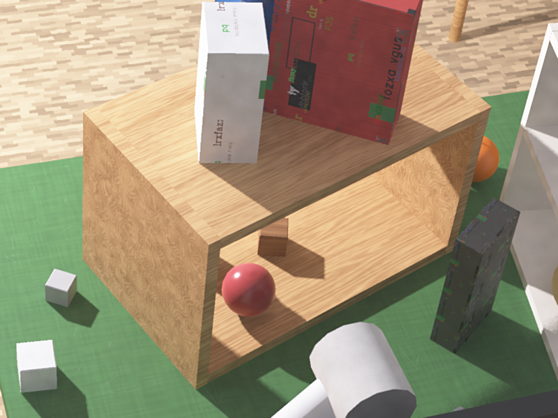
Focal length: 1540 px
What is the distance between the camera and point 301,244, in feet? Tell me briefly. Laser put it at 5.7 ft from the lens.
Depth: 5.7 ft.
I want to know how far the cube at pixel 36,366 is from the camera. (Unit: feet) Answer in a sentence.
The depth is 5.1 ft.
